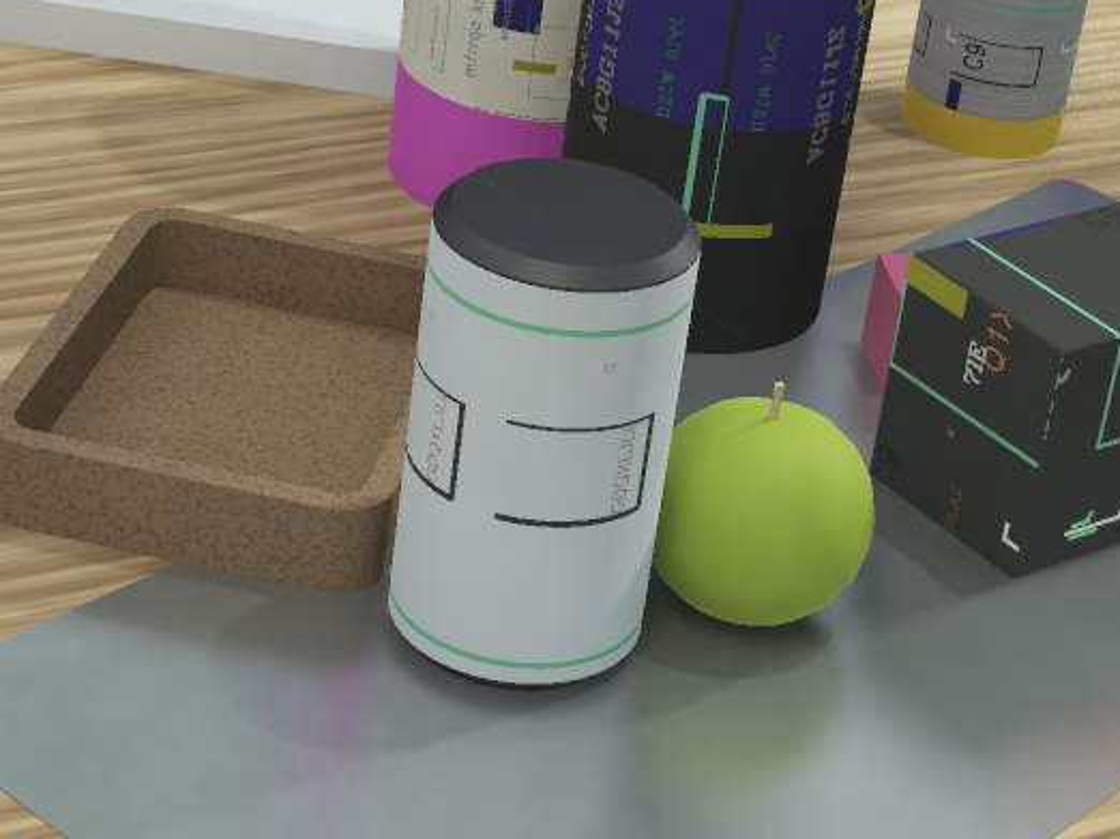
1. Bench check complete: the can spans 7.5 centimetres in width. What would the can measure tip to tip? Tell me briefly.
It's 15.5 centimetres long.
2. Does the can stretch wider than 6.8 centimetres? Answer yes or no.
Yes
